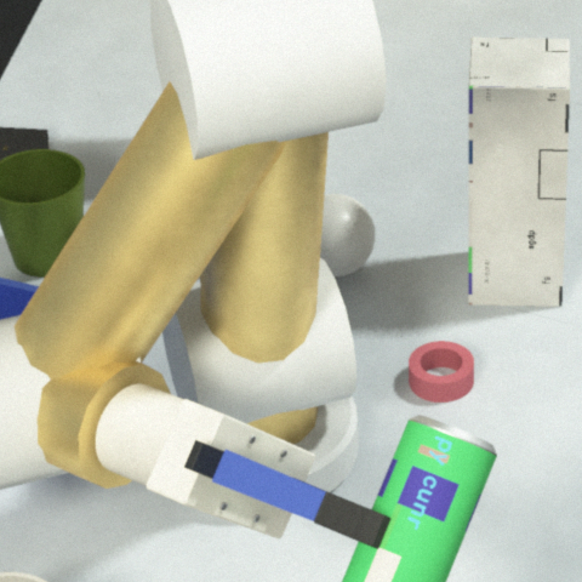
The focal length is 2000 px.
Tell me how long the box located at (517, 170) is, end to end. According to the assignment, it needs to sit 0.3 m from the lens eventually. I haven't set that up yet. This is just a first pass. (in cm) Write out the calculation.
Depth ≈ 154.8 cm
Opposite edges: (516, 304), (520, 37)
Size in pixels = √((520 - 516)² + (304 - 37)²) = 267 px
Real size = depth · size in pixels / focal length = 154.8 · 267 / 2000 = 20.7 cm
